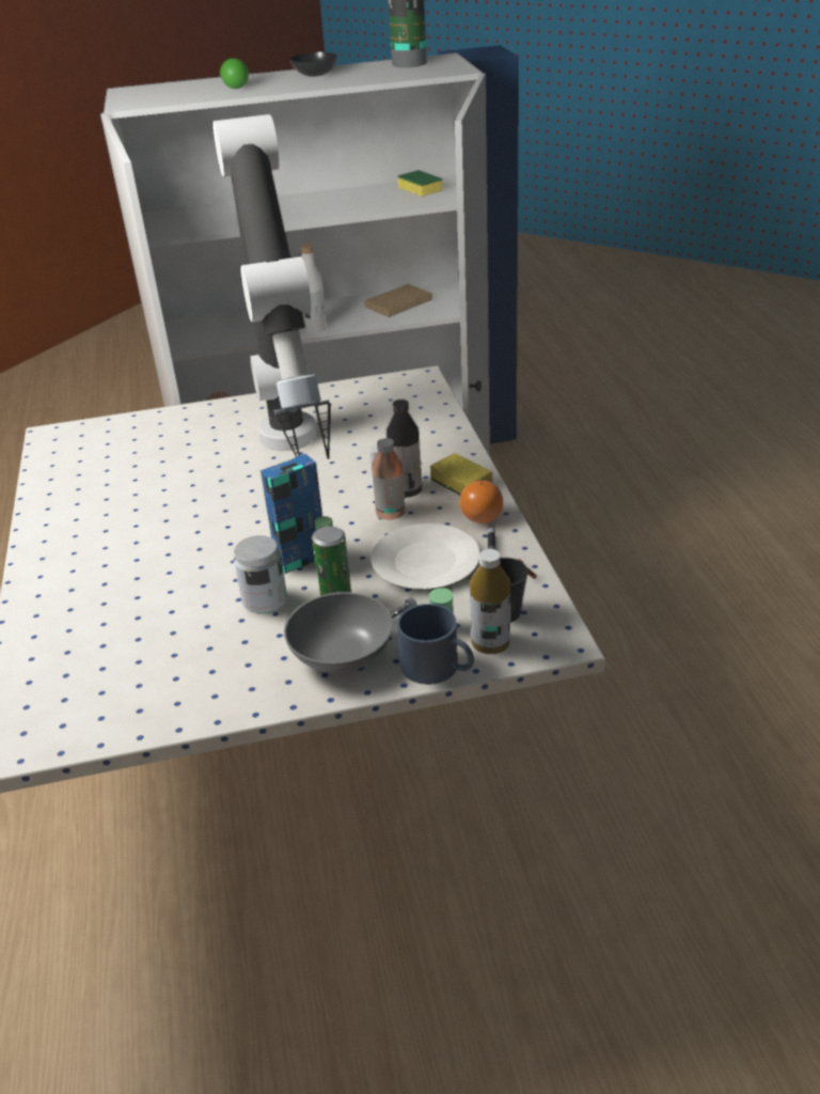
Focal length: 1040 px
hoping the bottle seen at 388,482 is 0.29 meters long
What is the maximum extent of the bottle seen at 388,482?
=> 0.16 meters end to end.
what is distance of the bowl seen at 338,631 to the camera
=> 1.66 meters or so.
